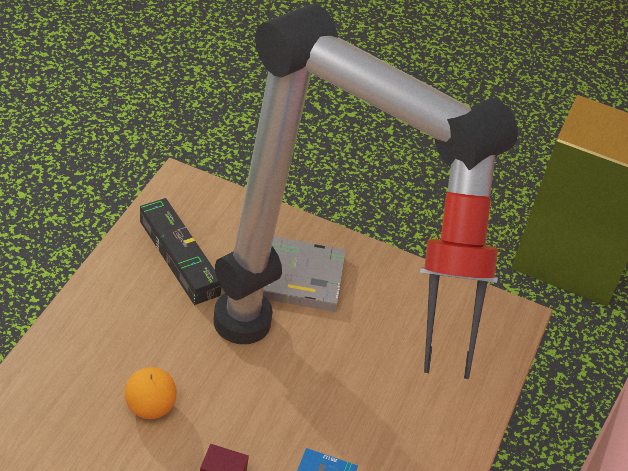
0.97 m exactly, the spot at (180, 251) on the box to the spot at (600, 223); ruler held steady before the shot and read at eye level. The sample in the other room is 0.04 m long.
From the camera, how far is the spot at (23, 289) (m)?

2.15

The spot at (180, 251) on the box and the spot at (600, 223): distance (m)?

0.97

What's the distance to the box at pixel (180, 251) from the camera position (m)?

1.48

